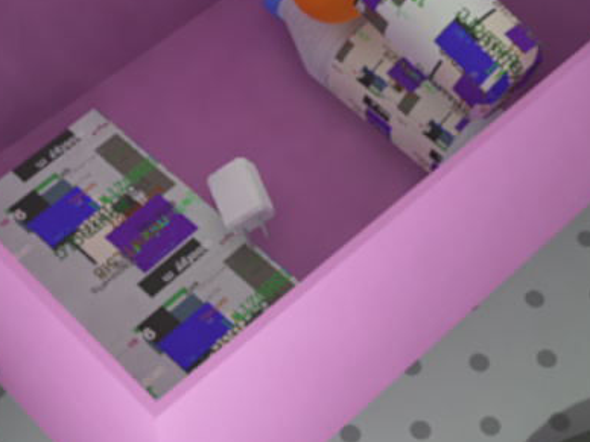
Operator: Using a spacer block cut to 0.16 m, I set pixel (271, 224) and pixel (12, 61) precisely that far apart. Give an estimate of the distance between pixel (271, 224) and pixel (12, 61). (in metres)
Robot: 0.16 m.
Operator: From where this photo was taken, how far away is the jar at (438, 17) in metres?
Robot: 0.613 m.
